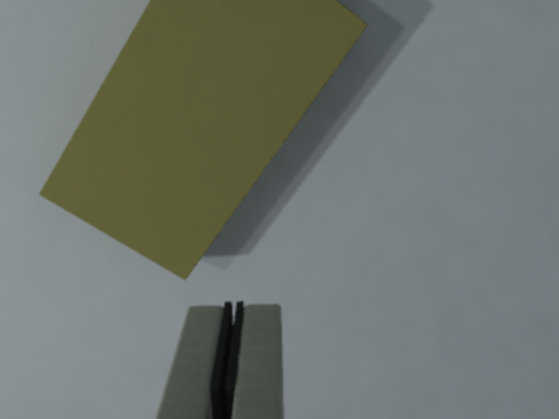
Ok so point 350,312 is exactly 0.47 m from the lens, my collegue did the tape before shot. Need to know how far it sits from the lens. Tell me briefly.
The distance between the lens and point 350,312 is 0.47 m.
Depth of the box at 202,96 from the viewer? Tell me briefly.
In camera coordinates, the box at 202,96 has a depth of 0.361 m.
